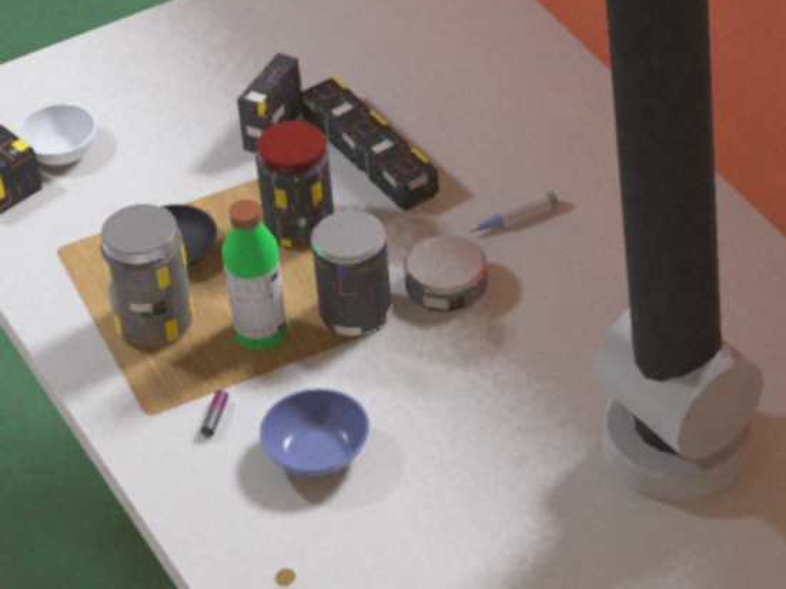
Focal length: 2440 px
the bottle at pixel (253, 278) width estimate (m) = 0.05
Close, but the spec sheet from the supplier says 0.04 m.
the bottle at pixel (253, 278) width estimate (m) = 0.04
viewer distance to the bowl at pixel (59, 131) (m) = 2.16
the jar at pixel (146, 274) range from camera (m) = 1.91
